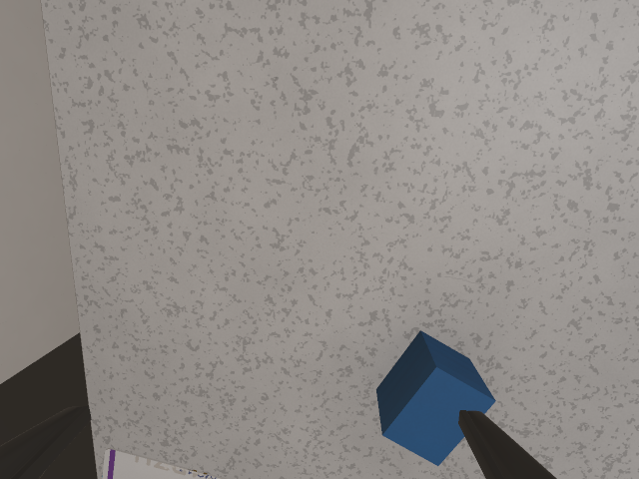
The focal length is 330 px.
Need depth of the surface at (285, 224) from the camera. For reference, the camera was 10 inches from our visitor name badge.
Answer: around 5.3 inches
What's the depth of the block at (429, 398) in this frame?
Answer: around 4.7 inches
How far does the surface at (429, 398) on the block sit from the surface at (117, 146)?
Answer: around 6.1 inches
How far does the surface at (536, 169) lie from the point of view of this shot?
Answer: around 4.8 inches
